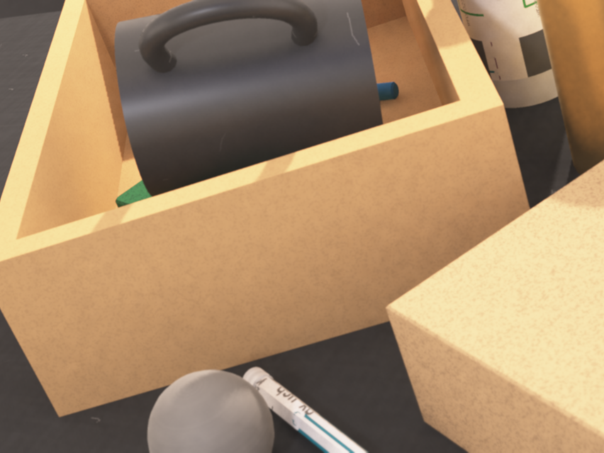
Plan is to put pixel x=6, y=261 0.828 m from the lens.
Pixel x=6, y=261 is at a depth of 0.435 m.
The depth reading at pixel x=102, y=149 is 0.618 m.
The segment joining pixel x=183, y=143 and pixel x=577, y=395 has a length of 0.21 m.
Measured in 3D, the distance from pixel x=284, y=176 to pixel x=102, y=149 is 0.218 m.
